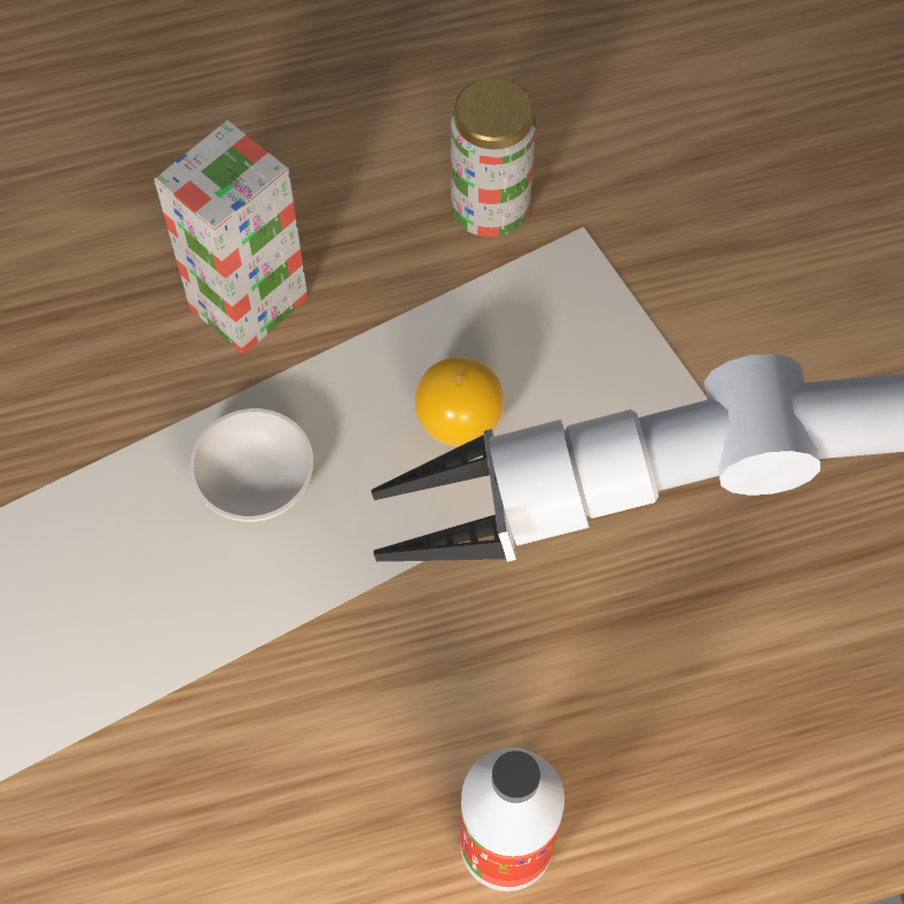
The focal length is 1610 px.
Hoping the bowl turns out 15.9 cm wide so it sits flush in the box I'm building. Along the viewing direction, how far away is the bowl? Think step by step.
True size ~ 9.7 cm
Edges: (191, 465), (312, 465)
Size in pixels = 312 - 191 = 121 px
Distance = focal length * true size / size in pixels = 1610 * 9.7 / 121 = 129.1 cm
